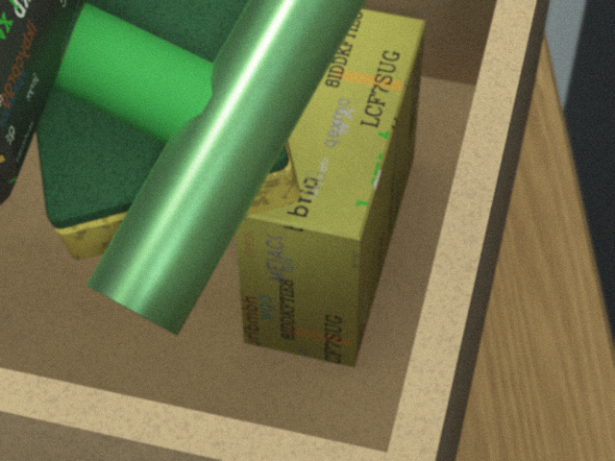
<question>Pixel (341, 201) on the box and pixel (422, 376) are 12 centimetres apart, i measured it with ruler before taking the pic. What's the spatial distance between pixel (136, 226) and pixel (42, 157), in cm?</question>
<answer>4 cm.</answer>
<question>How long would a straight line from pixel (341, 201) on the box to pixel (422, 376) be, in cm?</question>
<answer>12 cm.</answer>
